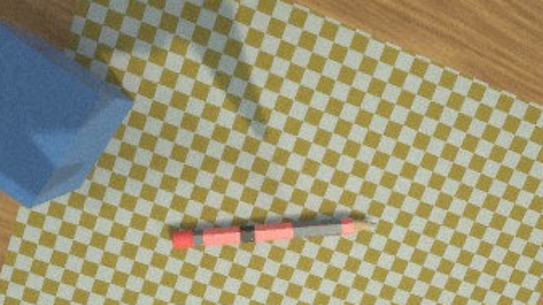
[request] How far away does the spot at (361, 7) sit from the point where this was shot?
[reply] 21.5 cm
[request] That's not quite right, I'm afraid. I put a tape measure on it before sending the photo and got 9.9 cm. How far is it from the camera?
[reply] 9.9 cm
